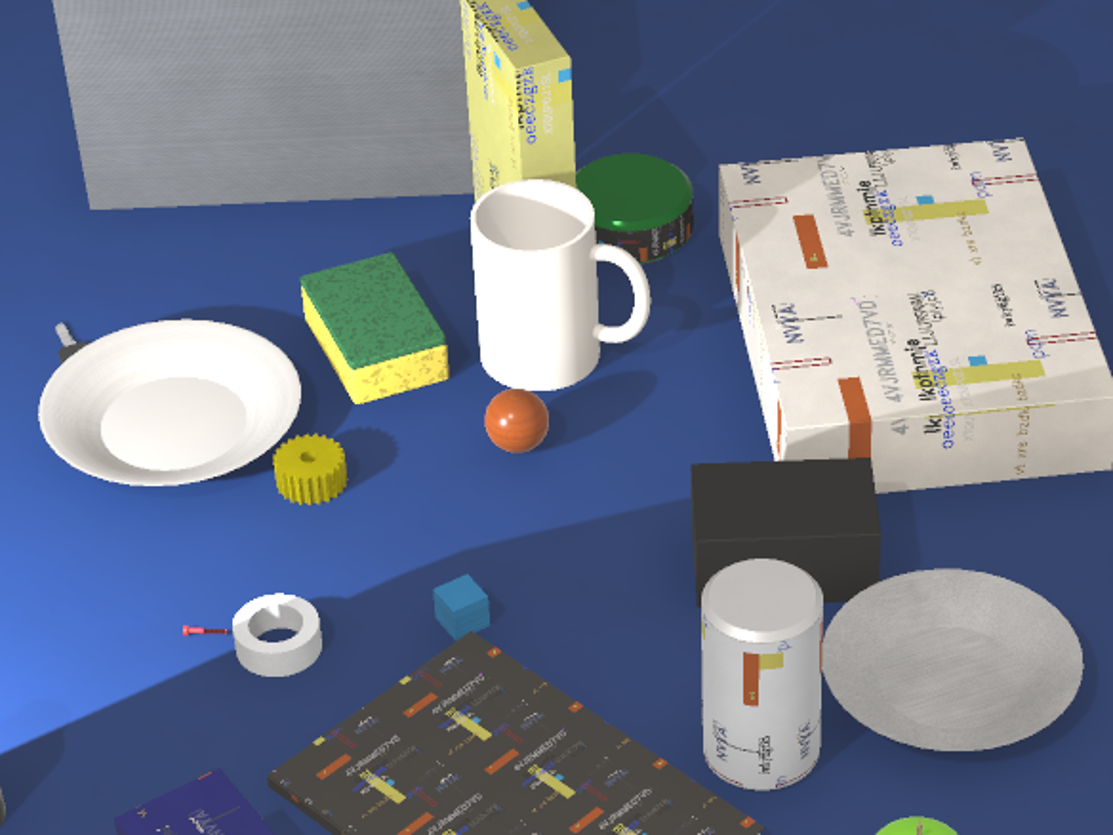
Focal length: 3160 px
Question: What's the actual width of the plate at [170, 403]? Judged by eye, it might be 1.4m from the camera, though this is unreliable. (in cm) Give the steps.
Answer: Depth ≈ 197.7 cm
Opposite edges: (40, 403), (298, 403)
Size in pixels = 298 - 40 = 258 px
Physical size = depth · size in pixels / focal length = 197.7 · 258 / 3160 = 16.1 cm
